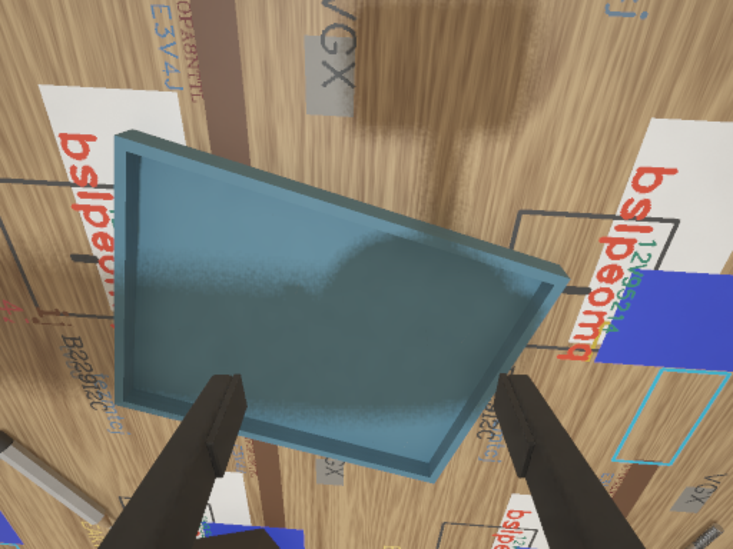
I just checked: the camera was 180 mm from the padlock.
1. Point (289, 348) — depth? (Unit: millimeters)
203
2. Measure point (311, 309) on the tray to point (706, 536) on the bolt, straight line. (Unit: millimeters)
295
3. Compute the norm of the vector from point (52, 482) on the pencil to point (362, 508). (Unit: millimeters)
204
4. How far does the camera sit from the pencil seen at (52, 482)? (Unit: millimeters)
264
